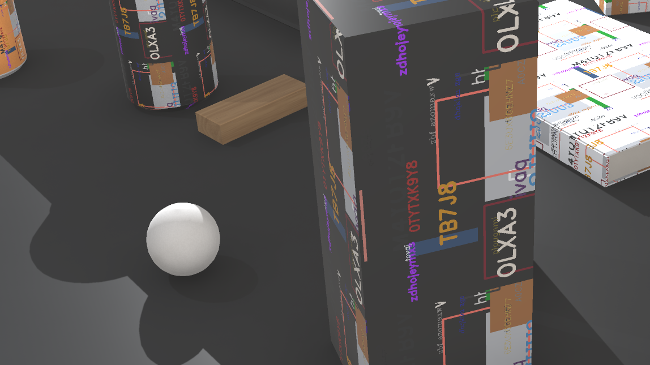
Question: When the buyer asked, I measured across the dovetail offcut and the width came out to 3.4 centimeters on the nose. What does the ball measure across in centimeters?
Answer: approximately 3.9 centimeters

